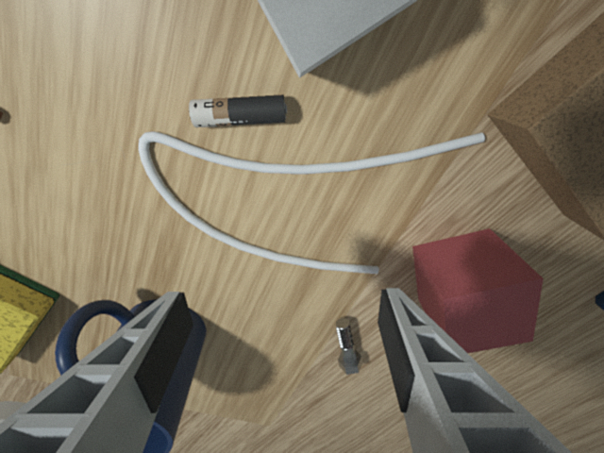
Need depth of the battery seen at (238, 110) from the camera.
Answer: In camera coordinates, the battery seen at (238, 110) has a depth of 160 mm.
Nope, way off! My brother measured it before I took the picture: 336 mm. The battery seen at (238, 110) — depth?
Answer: Along the camera's viewing axis, the battery seen at (238, 110) is 336 mm out.
